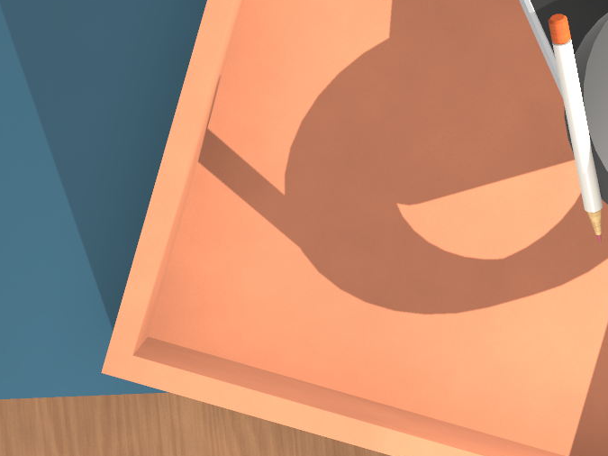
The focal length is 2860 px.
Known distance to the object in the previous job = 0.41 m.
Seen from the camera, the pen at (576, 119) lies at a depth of 1.15 m.
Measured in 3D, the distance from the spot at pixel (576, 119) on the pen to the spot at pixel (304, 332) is 0.18 m.
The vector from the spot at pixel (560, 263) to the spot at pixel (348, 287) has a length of 0.09 m.
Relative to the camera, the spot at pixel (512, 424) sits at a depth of 1.27 m.
